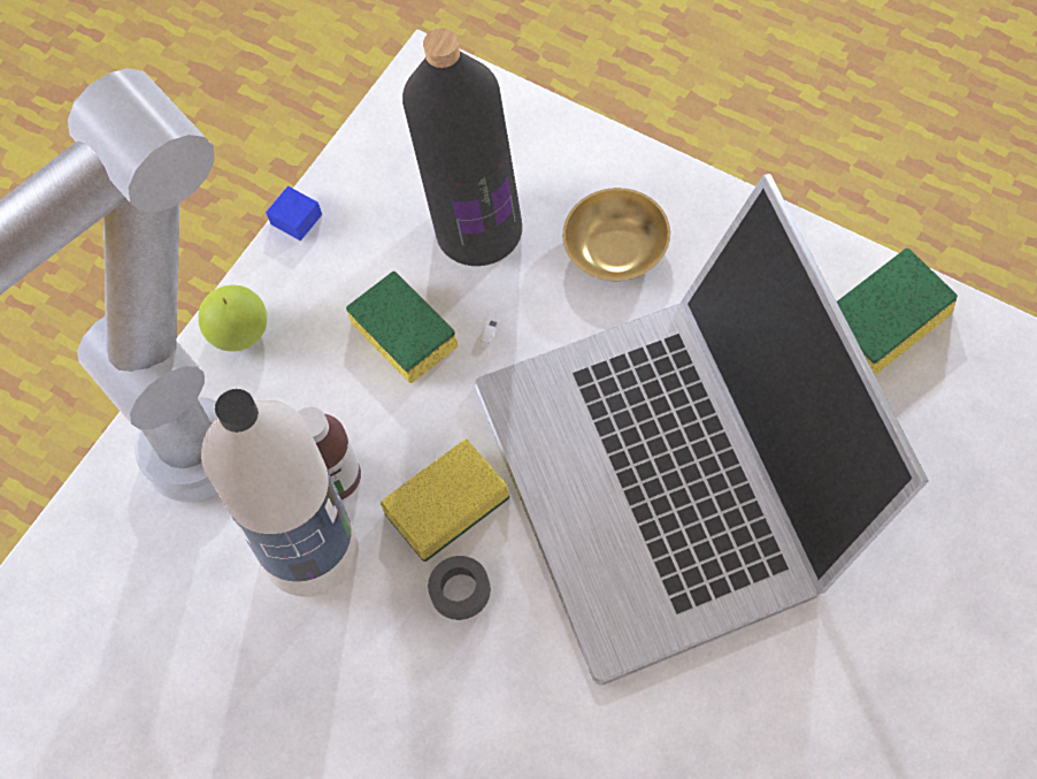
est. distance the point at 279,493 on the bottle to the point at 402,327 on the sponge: 0.3 m
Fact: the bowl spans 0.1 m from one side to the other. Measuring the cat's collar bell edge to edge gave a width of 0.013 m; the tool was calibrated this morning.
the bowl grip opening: 0.1 m
